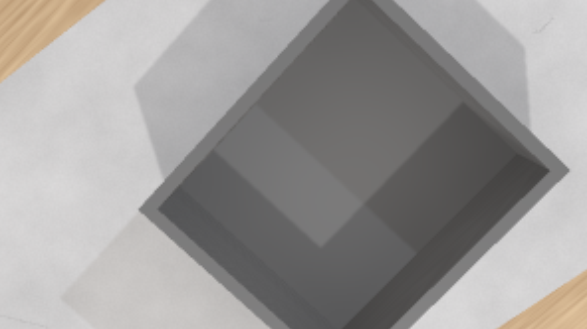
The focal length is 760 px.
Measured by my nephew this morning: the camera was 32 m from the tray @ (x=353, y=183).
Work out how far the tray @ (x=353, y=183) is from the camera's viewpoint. I think there's been a mix-up: it looks like 31.8 cm, not 32 m.
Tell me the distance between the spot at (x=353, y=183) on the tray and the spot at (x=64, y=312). ~13.9 cm
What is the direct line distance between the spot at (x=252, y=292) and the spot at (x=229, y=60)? I'd say 9.7 cm.
